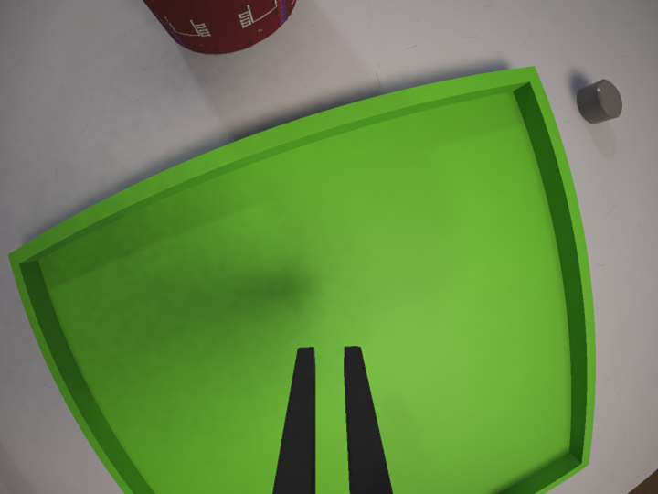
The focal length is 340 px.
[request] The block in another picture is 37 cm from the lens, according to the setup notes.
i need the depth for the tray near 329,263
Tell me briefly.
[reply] 14.1 cm or so.
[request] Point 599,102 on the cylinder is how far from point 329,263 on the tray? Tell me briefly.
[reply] Approximately 16.2 cm.
